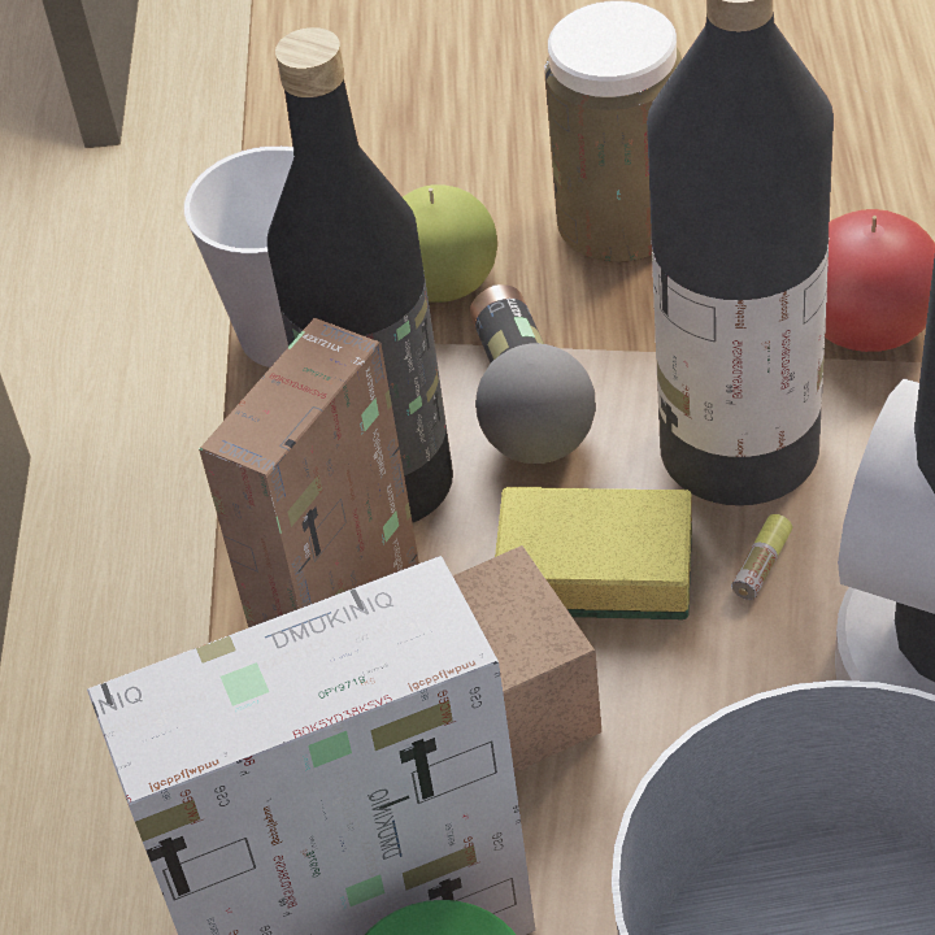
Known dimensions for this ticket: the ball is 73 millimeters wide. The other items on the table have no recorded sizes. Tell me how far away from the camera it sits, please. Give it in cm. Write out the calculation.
Physical size ≈ 7.3 cm, as given
Opposite edges: (475, 403), (595, 403)
Size in the image = 595 - 475 = 120 px
Focal length ≈ 2140 px
Depth = focal length · physical size / size in the image = 2140 · 7.3 / 120 = 130.2 cm
